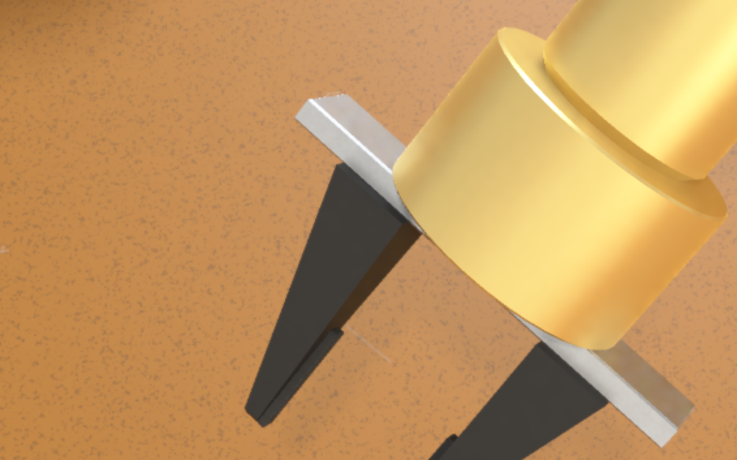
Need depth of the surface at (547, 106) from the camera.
34 centimeters

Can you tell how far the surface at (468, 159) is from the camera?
35 centimeters

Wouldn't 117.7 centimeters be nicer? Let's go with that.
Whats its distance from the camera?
35 centimeters

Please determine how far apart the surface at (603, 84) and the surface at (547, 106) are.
1.3 centimeters

